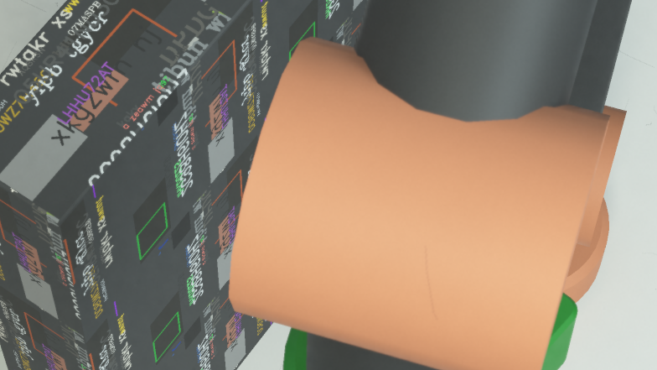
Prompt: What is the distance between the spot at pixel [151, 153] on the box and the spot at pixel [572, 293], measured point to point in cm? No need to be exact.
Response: They're about 33 cm apart.

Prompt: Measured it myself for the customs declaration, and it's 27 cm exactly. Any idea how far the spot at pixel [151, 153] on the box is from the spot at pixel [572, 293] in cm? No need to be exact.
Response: It comes to 27 cm.

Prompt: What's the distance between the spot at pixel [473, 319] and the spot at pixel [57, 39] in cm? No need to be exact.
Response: I get 29 cm.

